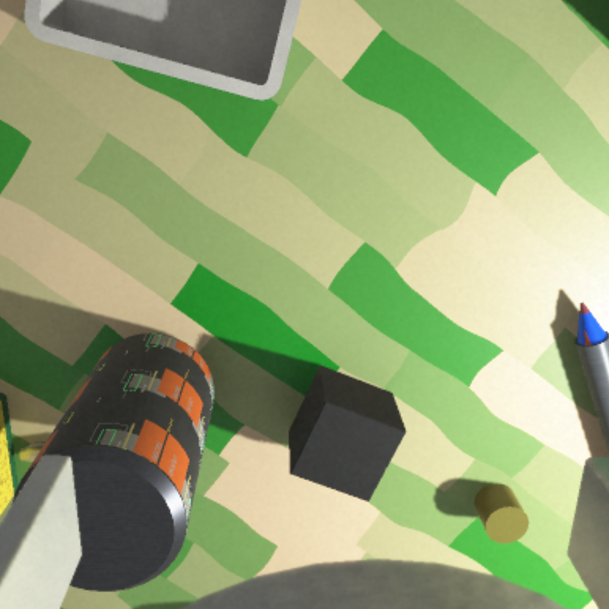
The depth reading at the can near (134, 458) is 242 mm.
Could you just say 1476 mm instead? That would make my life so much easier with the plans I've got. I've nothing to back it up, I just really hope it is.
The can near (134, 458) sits 242 mm from the camera.
